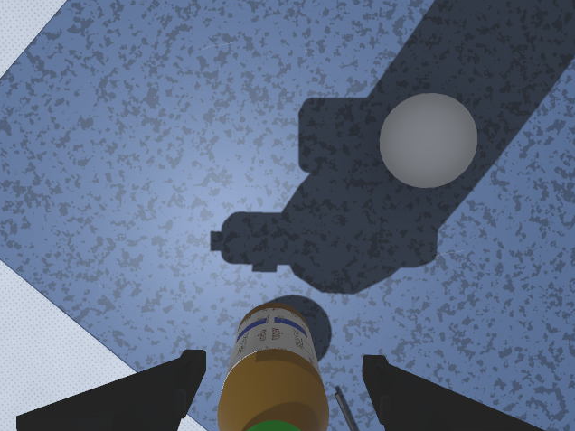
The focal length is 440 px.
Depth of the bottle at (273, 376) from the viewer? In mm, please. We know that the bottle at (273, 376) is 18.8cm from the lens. 188mm
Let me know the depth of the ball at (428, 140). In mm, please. 242mm
